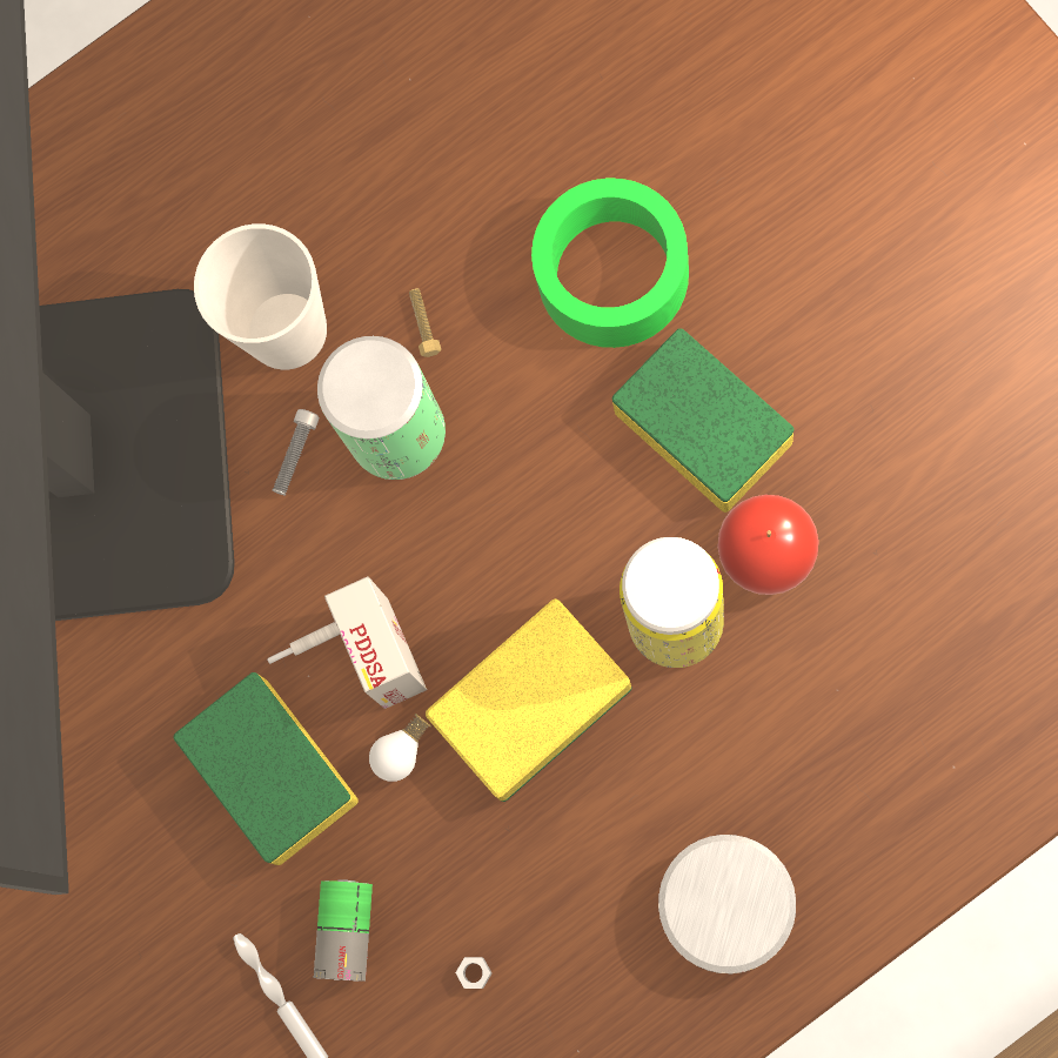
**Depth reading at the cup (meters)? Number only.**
1.51

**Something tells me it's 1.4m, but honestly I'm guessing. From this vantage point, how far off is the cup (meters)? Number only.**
1.51

